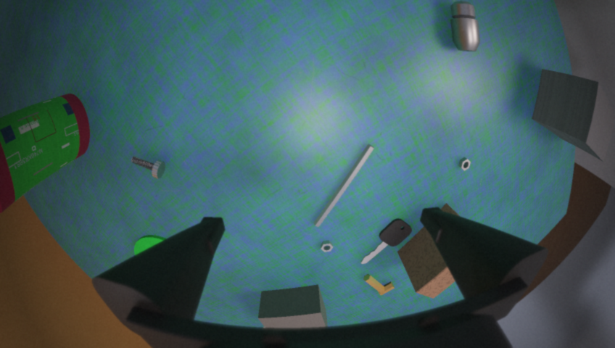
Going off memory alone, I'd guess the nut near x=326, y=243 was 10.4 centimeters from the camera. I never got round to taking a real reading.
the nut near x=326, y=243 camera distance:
19.4 centimeters.
